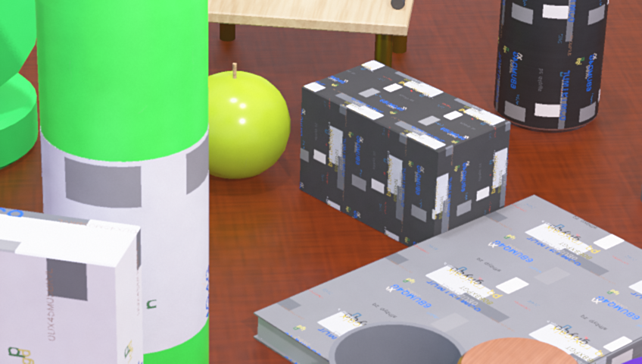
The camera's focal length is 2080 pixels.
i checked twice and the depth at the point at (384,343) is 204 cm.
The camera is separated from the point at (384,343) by 204 cm.
